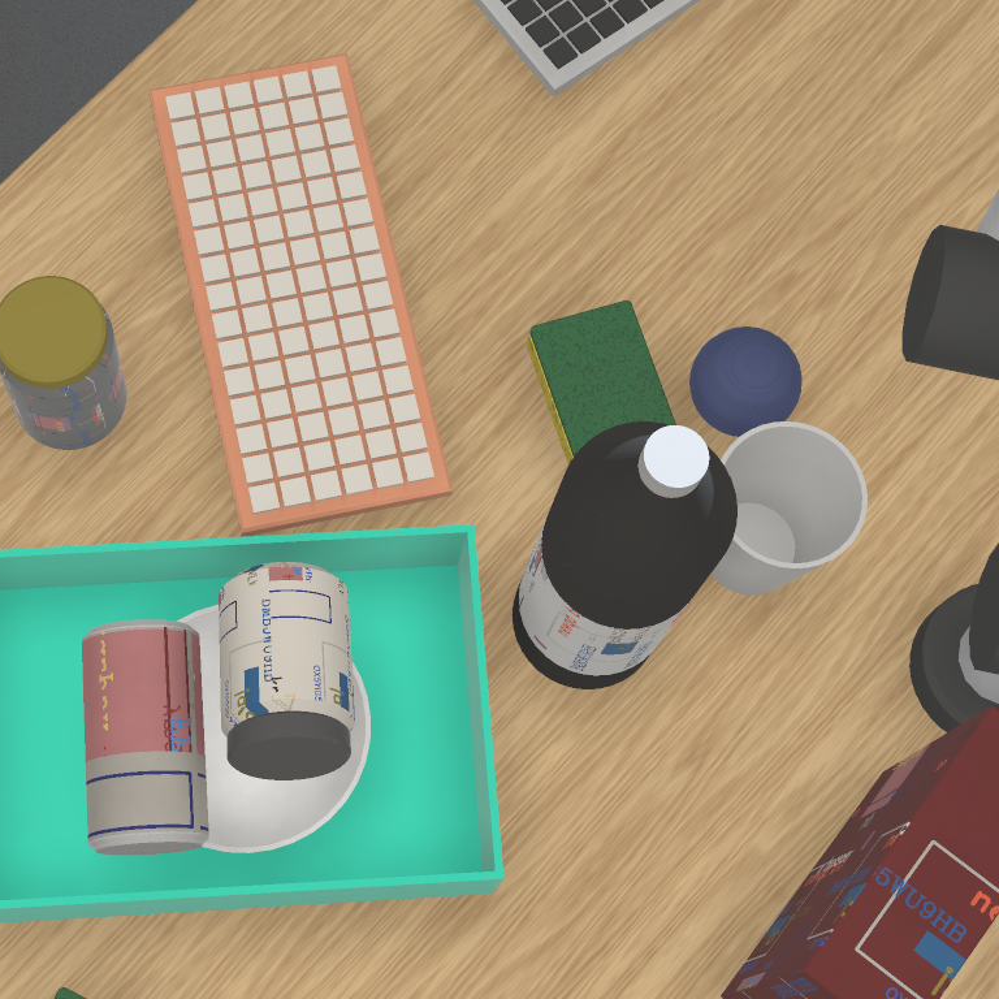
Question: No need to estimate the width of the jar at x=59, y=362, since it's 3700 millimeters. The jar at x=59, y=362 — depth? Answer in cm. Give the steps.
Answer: 3700 millimeters can't be right, so I'll go by the picture.
Physical span ≈ 6.7 cm
Edge pixels: (3, 381), (115, 344)
Apparent span = √((115 − 3)² + (381 − 344)²) = 118 px
Focal length ≈ 2070 px
Distance from the camera = focal length × physical span / apparent span = 2070 × 6.7 / 118 = 117.5 cm
